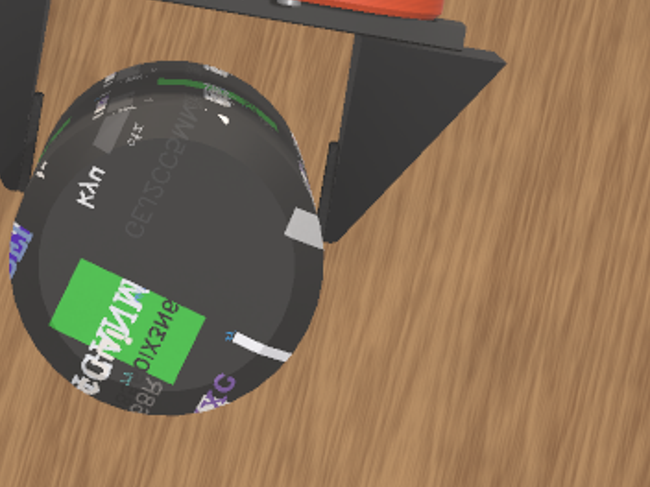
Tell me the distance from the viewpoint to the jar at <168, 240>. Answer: Roughly 72.1 cm from the viewpoint.
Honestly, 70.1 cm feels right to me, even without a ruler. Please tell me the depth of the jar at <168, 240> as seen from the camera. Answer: Roughly 72.1 cm.
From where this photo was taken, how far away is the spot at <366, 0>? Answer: 76.6 cm from the camera.
